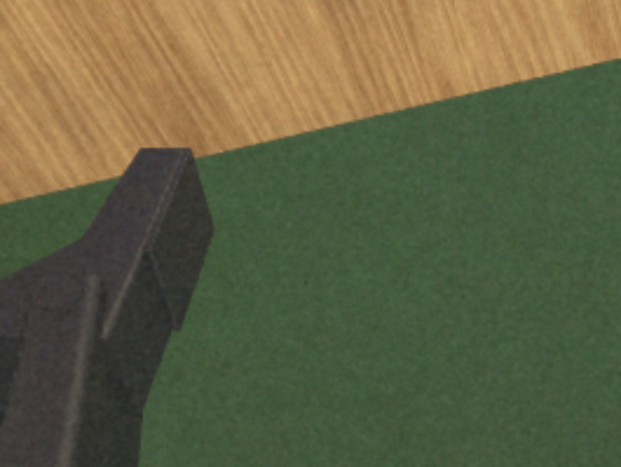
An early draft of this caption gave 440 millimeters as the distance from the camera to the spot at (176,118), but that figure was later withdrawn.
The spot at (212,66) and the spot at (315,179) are 1088 millimeters apart.
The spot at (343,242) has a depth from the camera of 1751 millimeters.
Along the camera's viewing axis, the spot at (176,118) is 591 millimeters out.
